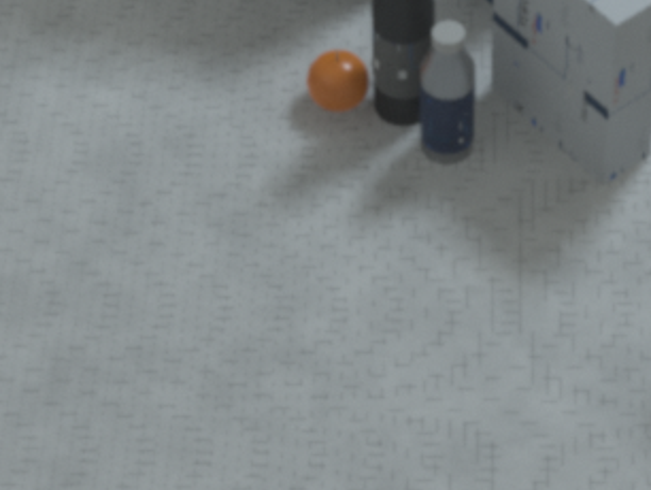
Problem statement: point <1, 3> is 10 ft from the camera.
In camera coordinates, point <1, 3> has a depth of 10 ft.
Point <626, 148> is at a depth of 9 ft.
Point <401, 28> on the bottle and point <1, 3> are 2 ft apart.
